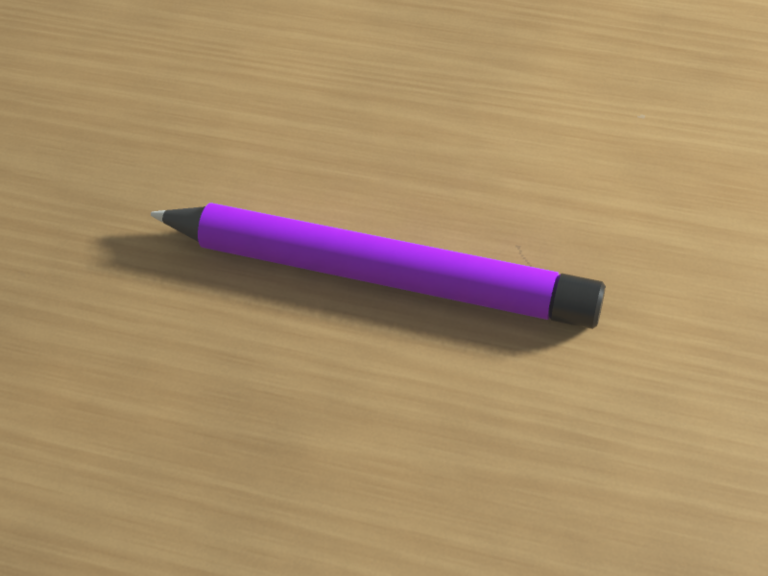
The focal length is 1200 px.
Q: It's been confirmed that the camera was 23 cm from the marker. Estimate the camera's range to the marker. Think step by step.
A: Distance = 23.0 cm (your figure)
Answer: 23.0 cm
